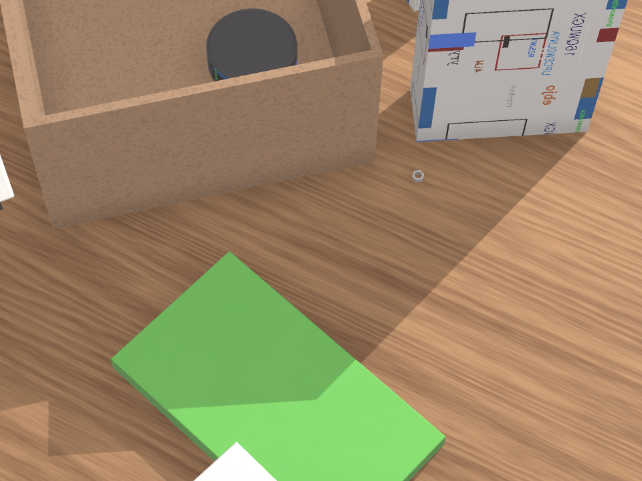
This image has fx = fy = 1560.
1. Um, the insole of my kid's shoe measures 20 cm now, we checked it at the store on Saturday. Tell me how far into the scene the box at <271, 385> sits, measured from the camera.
about 131 cm
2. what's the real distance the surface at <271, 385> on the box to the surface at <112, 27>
about 41 cm
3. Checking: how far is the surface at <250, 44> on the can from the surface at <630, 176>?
about 37 cm
